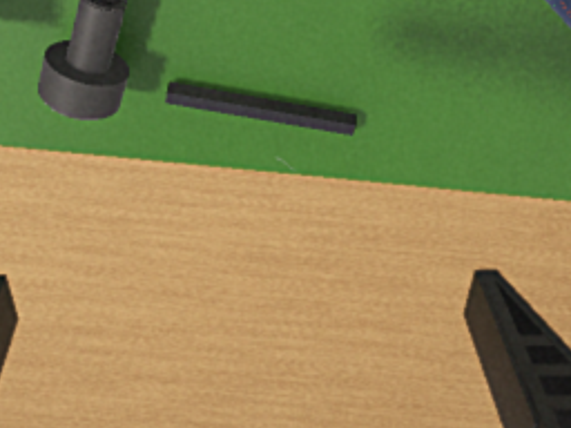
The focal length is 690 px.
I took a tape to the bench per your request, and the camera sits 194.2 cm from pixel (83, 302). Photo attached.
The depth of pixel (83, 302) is 194.2 cm.
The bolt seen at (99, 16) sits 25.2 cm from the camera.
